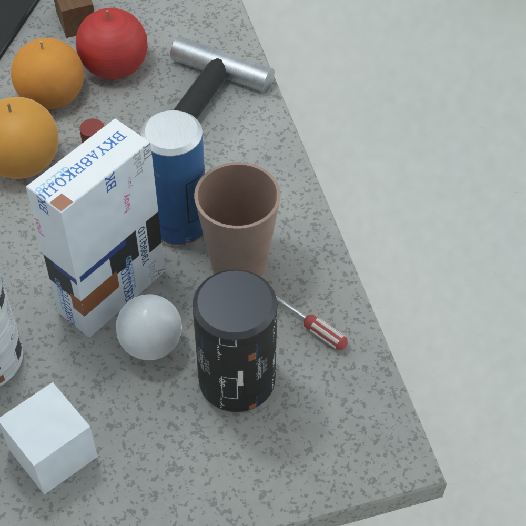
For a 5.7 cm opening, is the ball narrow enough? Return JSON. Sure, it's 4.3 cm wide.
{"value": true}
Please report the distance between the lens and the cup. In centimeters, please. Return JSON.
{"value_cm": 79.5}
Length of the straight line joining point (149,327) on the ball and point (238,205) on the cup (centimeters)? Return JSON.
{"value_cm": 11.9}
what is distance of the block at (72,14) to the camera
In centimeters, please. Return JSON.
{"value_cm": 93.5}
